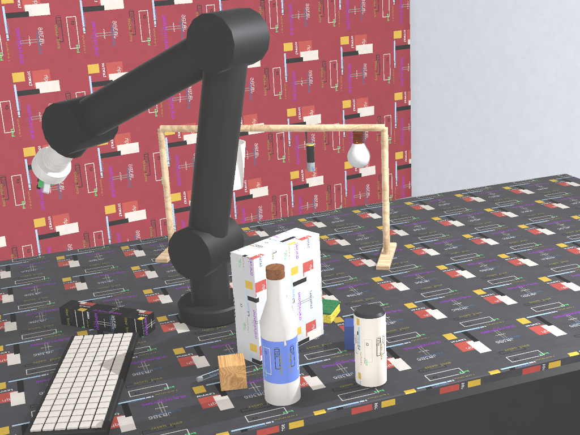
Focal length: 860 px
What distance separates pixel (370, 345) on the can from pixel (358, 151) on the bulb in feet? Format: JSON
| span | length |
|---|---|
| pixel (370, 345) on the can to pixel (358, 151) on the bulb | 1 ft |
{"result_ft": 1}
